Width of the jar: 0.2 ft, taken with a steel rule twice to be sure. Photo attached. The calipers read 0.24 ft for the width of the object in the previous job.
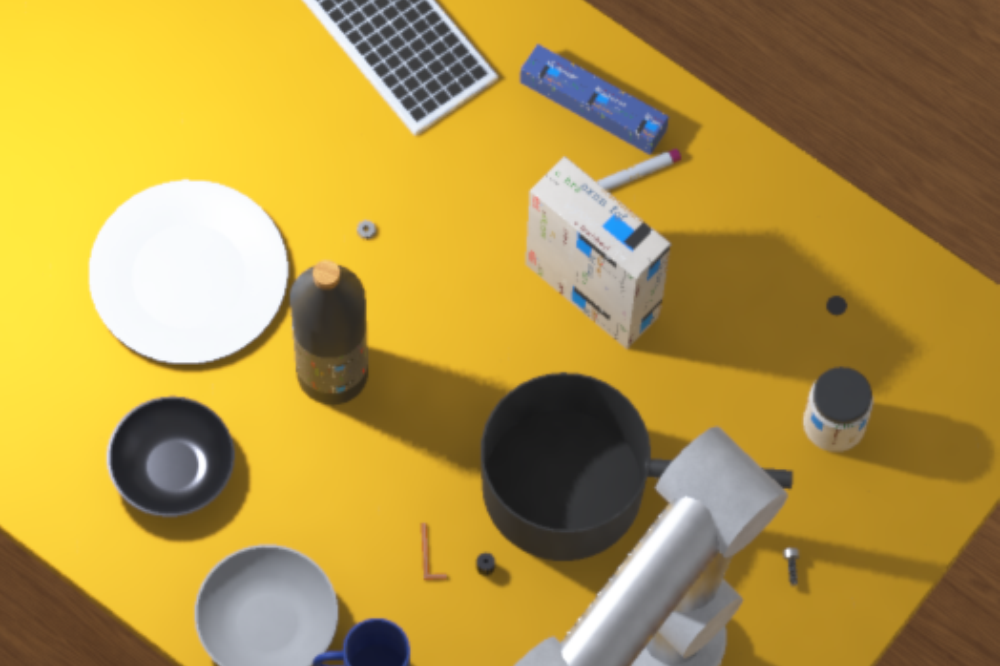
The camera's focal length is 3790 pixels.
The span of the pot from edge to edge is 0.6 ft.
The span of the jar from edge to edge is 0.2 ft.
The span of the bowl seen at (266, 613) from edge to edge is 0.5 ft.
